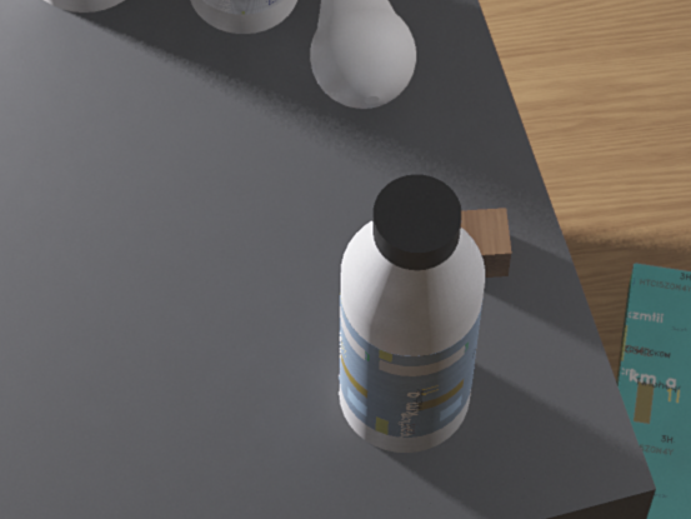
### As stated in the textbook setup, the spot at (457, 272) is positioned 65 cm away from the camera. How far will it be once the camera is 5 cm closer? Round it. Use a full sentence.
Going by the figure you gave, it's 60 cm.

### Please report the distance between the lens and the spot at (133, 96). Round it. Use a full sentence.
In camera coordinates, the spot at (133, 96) has a depth of 78 cm.

